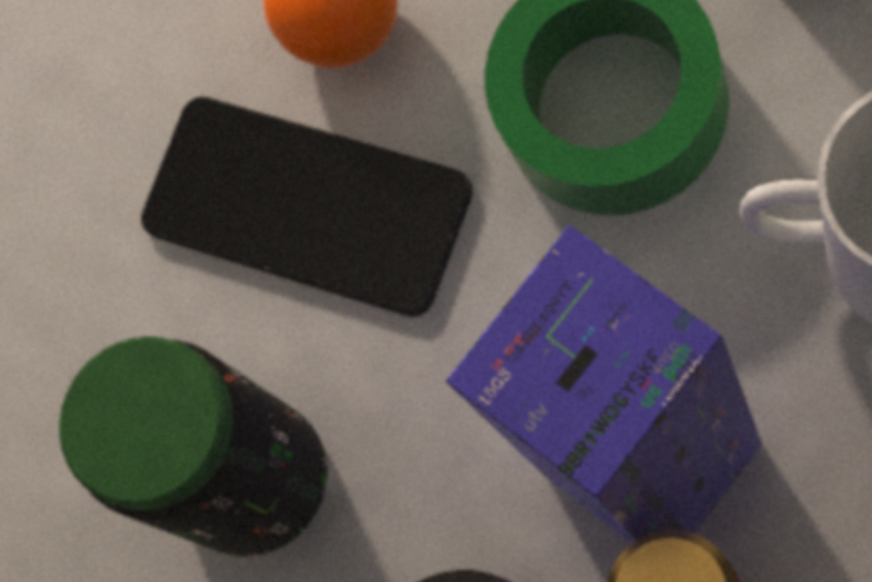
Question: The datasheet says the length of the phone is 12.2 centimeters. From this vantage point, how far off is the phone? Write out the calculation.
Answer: Physical span ≈ 12.2 cm (given)
Edges: (162, 159), (453, 249)
Apparent span = √((453 − 162)² + (249 − 159)²) = 305 px
Focal length ≈ 1970 px
Depth = focal length × physical span ÷ apparent span = 1970 × 12.2 ÷ 305 = 78.8 cm
